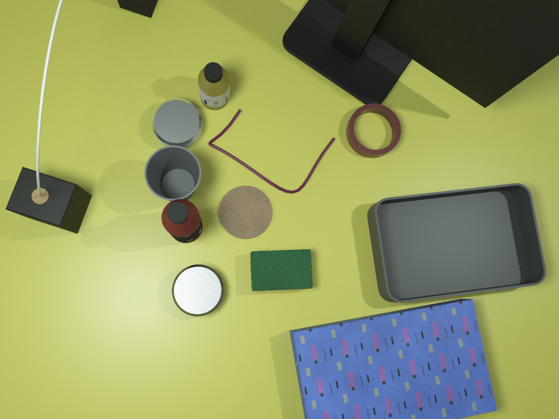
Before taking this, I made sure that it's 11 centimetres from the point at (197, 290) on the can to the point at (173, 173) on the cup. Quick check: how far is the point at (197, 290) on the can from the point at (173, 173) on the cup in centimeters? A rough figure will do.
11 centimetres
